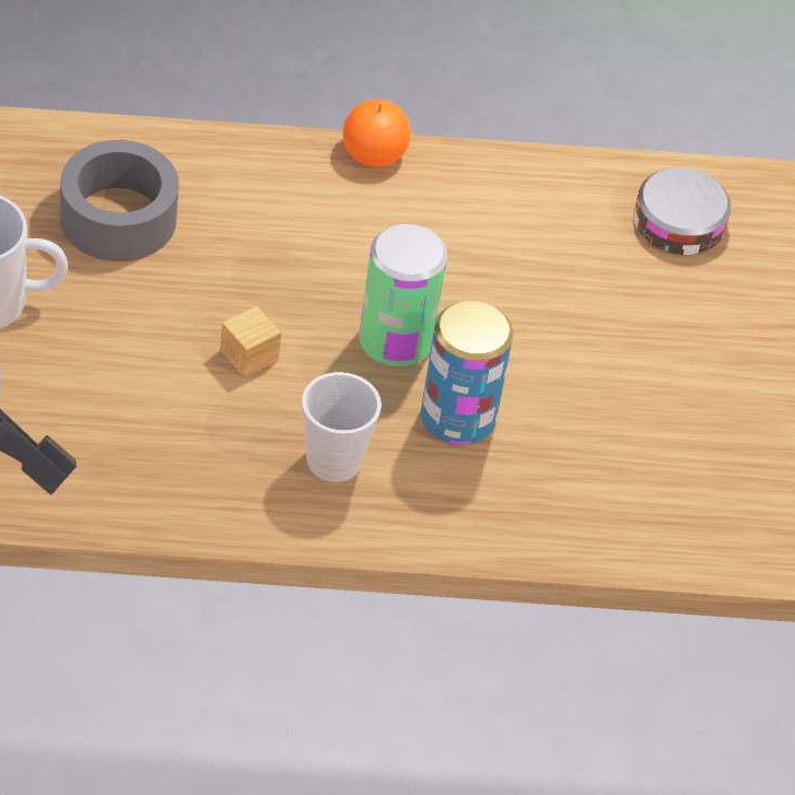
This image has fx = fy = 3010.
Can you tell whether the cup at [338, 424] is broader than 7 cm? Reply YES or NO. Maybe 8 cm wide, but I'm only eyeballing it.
NO
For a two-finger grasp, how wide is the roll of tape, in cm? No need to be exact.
Roughly 11 cm
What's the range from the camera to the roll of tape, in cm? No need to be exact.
Roughly 269 cm
